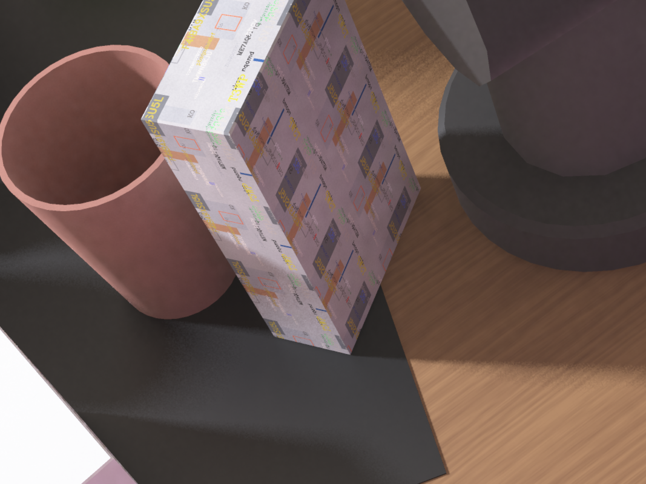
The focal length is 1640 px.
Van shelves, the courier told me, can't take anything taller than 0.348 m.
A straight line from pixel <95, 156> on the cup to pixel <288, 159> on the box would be 0.147 m long.
